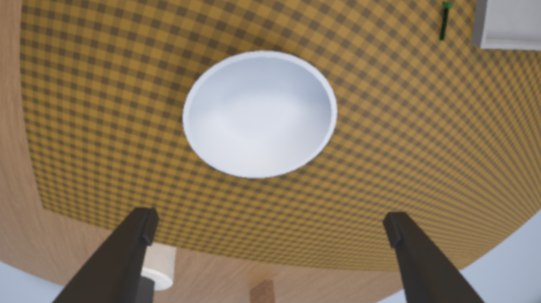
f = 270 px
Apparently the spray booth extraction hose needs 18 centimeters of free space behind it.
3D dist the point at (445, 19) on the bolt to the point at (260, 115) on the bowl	14 centimeters
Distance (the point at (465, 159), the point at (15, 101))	179 centimeters
